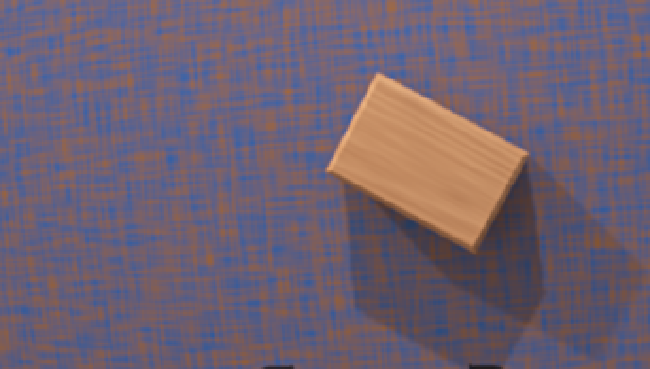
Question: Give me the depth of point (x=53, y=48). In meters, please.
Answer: About 0.257 meters.

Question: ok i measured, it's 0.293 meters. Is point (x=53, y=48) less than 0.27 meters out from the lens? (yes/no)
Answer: no

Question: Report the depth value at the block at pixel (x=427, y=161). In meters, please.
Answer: Depth: 0.24 meters.

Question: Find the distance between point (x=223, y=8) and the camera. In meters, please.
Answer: That's 0.279 meters.

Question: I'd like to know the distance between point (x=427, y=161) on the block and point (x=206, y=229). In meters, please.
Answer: I get 0.087 meters.

